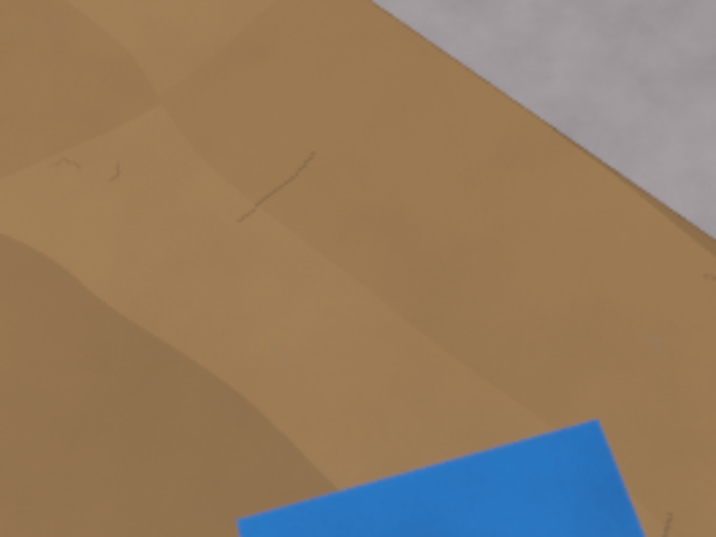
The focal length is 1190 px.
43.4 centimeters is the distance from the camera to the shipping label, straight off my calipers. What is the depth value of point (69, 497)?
Roughly 23.5 centimeters.
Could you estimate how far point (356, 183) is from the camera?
Roughly 27.4 centimeters.
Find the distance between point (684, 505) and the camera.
Roughly 21.7 centimeters.
